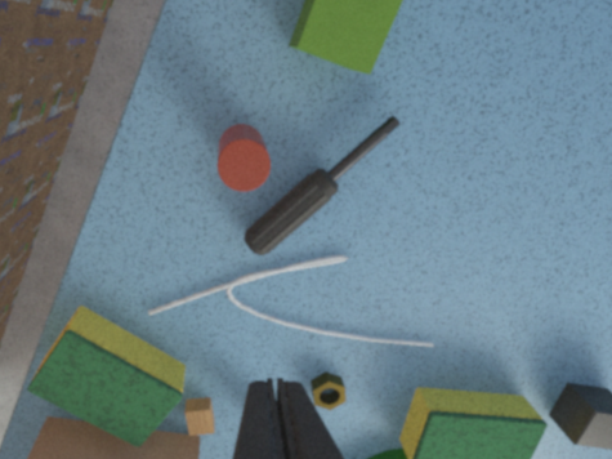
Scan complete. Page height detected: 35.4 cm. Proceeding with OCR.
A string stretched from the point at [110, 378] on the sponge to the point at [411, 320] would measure 23.4 cm.
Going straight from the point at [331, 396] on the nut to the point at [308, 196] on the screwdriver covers 18.1 cm.
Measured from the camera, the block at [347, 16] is 26.2 cm away.
